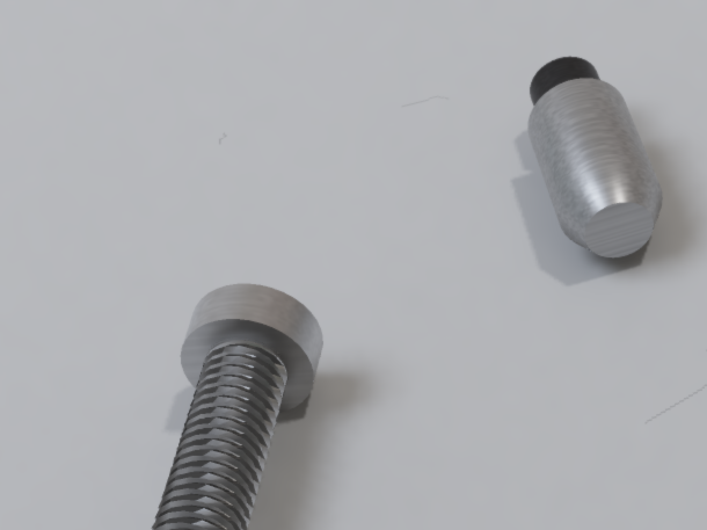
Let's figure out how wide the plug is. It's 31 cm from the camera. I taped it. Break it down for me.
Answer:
Distance from the camera = 31.0 cm (from the question)
Edges: (543, 174), (640, 139)
Apparent size = sqrt((640 - 543)^2 + (174 - 139)^2) = 103 px
Focal length ≈ 2120 px
Physical size = distance from the camera * apparent size / focal length = 31.0 * 103 / 2120 = 1.5 cm
